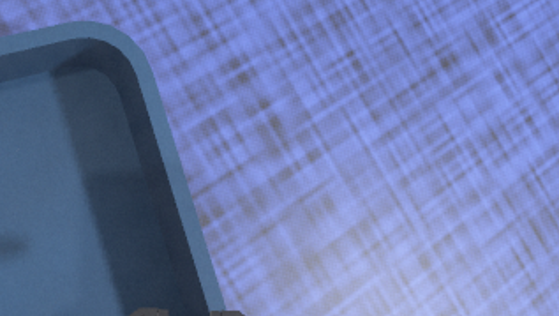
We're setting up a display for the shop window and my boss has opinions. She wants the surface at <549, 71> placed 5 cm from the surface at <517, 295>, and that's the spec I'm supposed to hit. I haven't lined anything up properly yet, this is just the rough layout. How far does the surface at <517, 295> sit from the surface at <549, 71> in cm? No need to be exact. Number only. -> 9
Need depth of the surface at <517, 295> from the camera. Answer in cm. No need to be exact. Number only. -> 23
